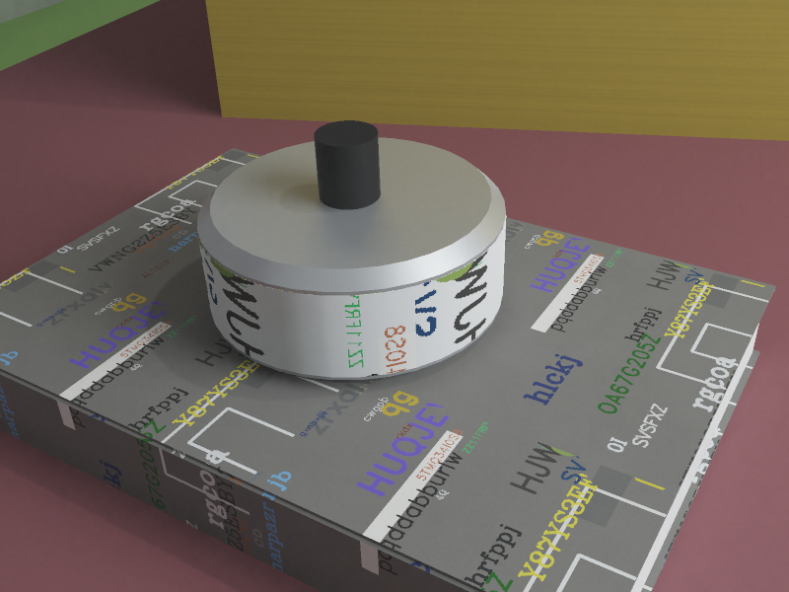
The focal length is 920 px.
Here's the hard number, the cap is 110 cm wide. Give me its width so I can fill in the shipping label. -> 110 cm can't be right. It looks like about 1.7 cm.
